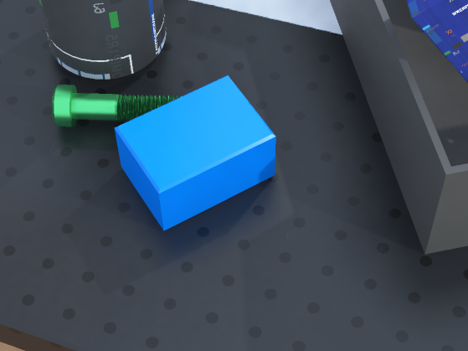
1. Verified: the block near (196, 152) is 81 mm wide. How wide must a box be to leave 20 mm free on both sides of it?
121 mm.
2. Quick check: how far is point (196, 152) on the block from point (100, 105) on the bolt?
80 mm.
